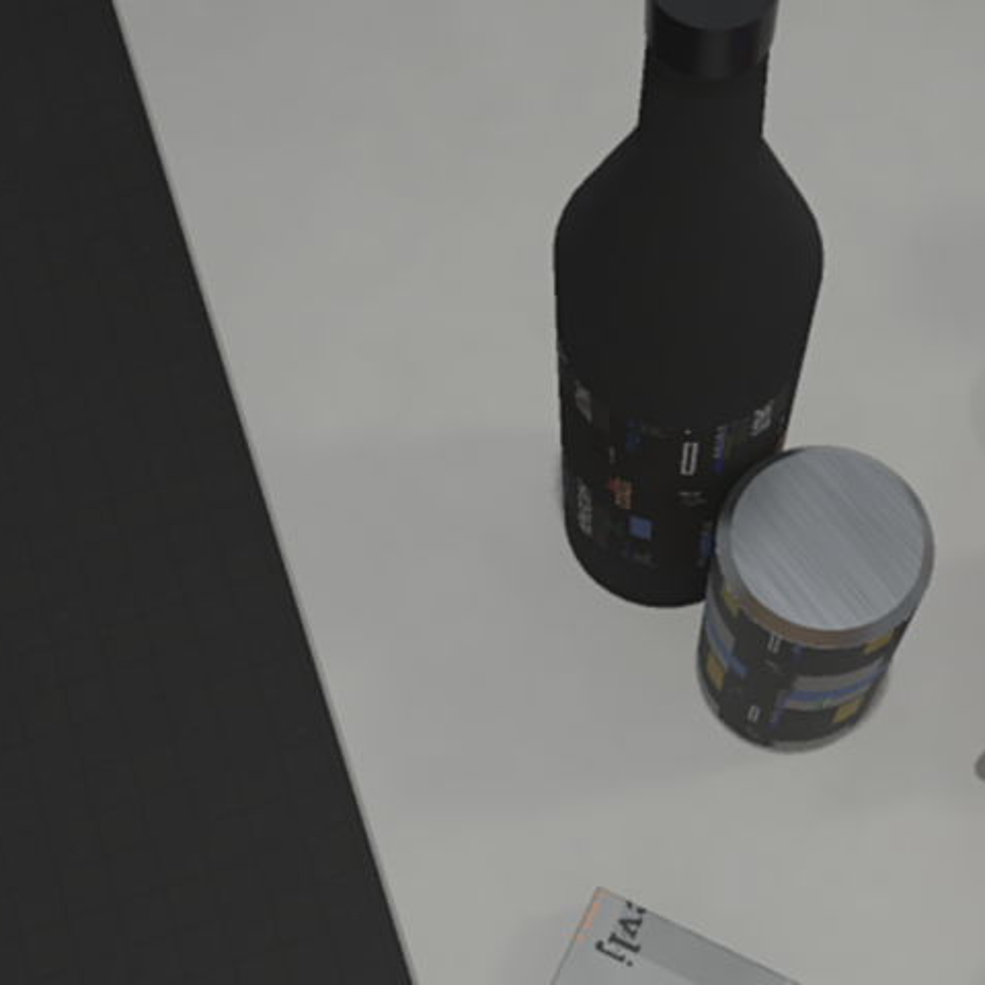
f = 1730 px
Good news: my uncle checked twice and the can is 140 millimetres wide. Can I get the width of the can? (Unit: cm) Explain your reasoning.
Actual size ≈ 14.0 cm (as stated)
Answer: 14.0 cm
